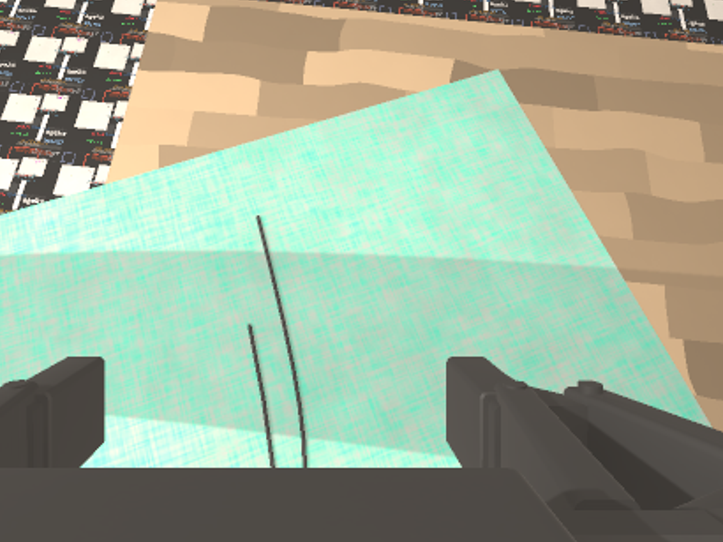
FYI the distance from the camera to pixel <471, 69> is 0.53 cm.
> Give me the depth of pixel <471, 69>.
It looks closer to 0.53 metres, so I'd double-check that 0.53 cm.
